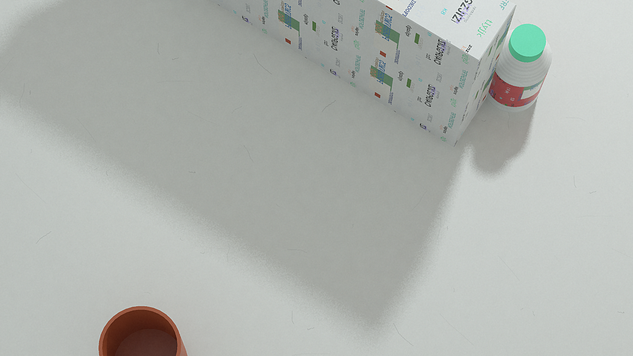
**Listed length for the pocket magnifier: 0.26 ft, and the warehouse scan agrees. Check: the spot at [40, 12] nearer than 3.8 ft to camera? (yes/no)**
No

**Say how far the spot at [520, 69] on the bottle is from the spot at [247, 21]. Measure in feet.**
0.9

